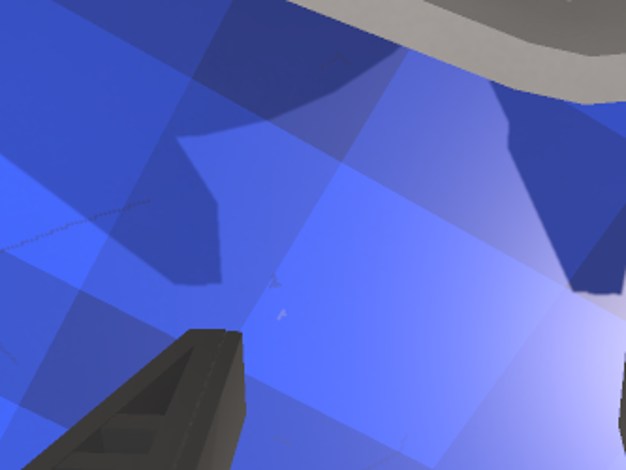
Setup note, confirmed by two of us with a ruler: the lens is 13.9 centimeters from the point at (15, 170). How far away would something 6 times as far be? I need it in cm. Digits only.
83.4
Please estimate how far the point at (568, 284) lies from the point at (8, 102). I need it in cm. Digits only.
6.6
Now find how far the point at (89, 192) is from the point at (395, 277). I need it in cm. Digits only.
3.6
